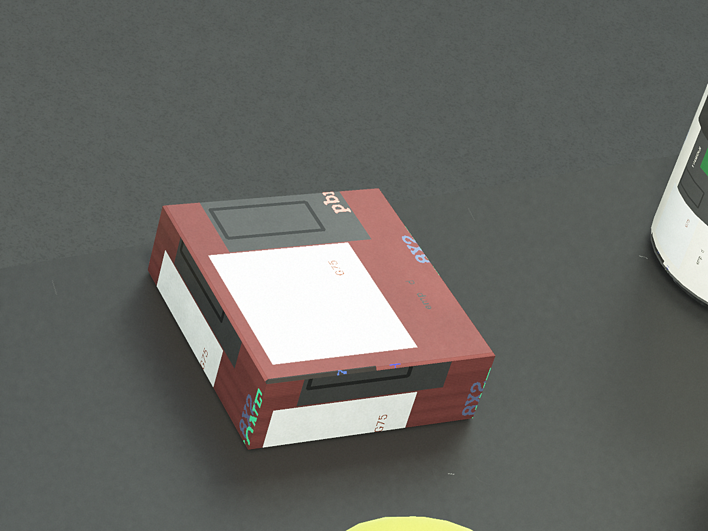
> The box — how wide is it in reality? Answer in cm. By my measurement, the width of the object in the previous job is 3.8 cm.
8.3 cm.
